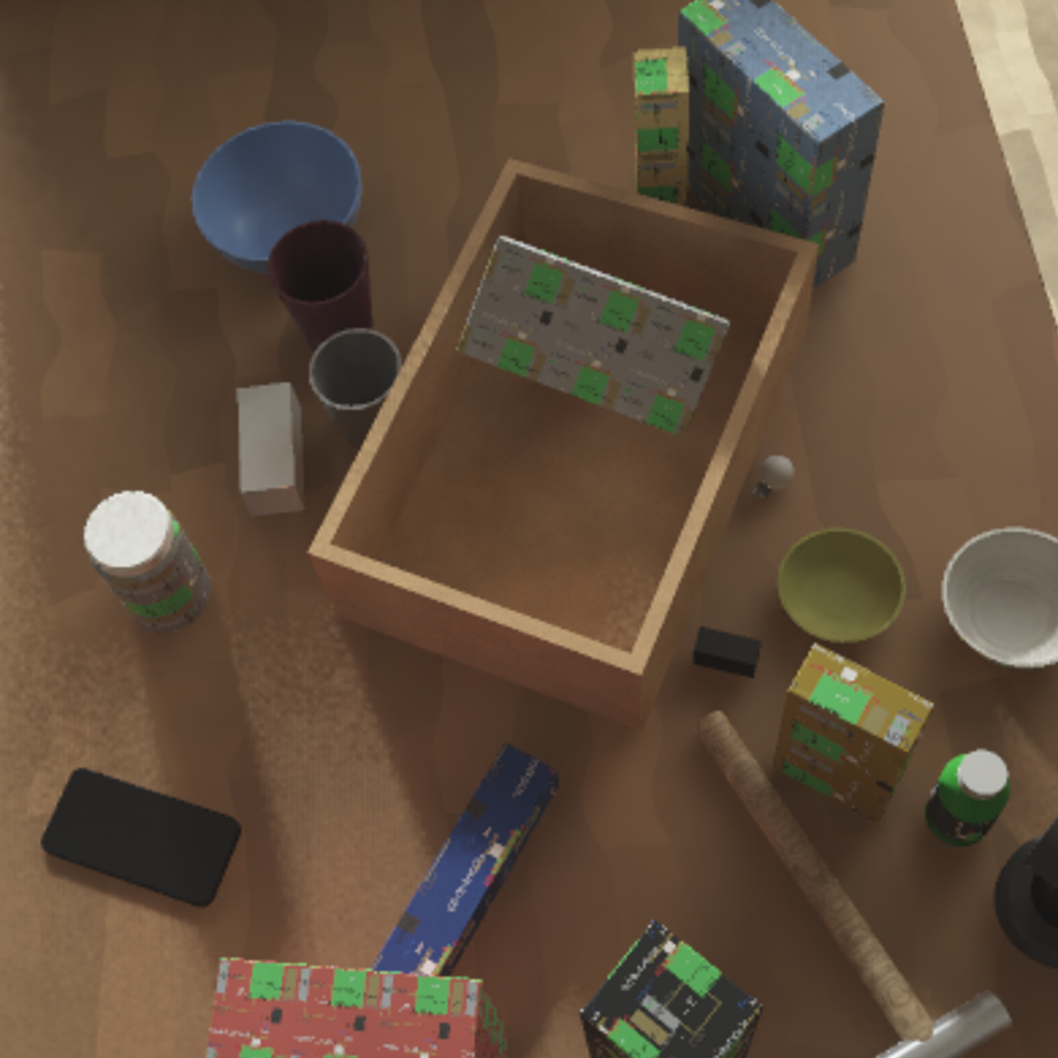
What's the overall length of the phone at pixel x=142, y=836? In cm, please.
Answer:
approx. 14.1 cm
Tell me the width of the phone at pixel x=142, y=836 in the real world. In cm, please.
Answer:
approx. 6.8 cm
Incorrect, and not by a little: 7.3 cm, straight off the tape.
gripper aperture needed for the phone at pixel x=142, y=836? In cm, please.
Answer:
7.3 cm
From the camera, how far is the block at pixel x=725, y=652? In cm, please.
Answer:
approx. 131.2 cm
